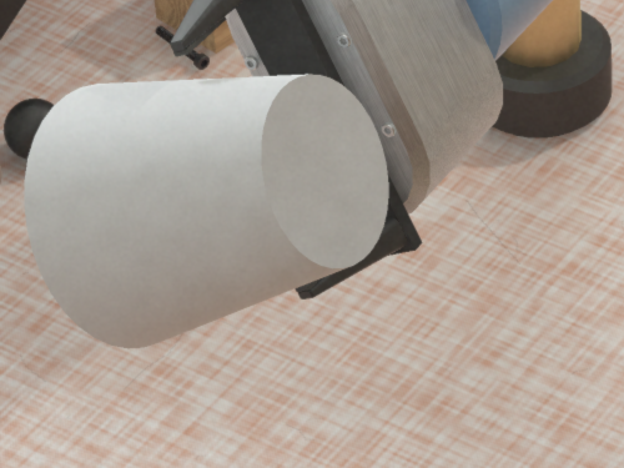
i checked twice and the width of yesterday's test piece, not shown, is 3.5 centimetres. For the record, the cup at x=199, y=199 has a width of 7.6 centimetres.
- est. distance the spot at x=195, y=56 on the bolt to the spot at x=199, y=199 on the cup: 62.3 centimetres
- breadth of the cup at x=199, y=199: 7.6 centimetres
